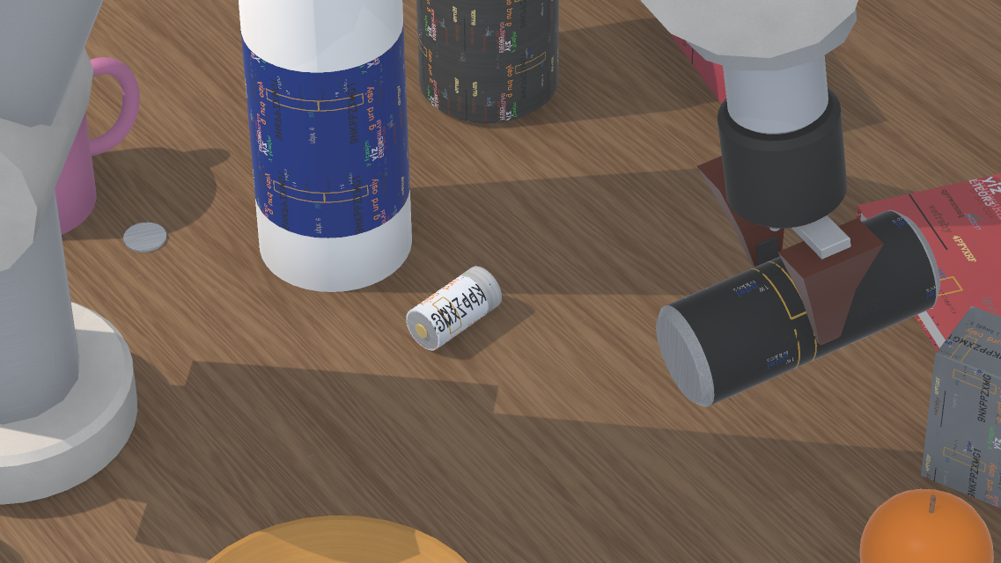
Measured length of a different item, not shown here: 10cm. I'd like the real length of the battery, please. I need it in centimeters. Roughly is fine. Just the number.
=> 6
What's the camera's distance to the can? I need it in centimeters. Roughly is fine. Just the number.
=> 137
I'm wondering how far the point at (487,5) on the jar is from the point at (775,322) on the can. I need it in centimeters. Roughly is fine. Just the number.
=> 37
